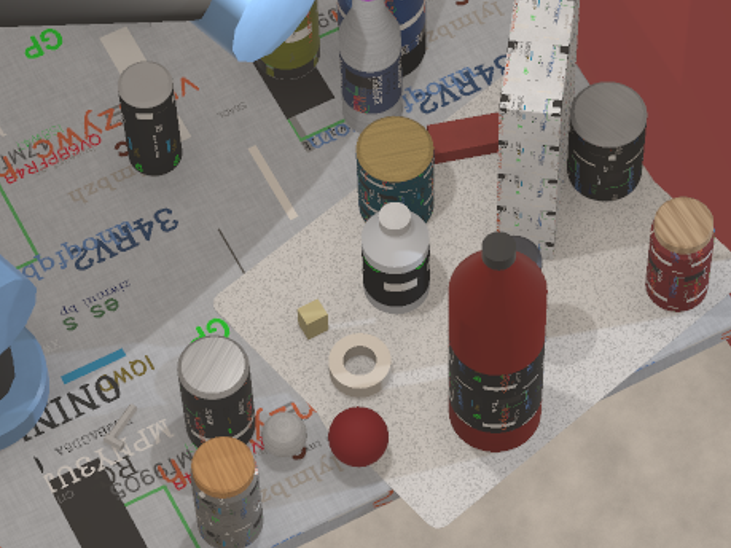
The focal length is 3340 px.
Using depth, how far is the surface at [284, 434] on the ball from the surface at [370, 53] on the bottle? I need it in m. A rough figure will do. 0.4
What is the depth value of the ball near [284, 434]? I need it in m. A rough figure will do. 3.1
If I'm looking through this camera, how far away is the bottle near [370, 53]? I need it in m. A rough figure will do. 3.2
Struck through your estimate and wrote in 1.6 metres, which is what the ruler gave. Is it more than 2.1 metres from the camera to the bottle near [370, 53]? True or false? False.
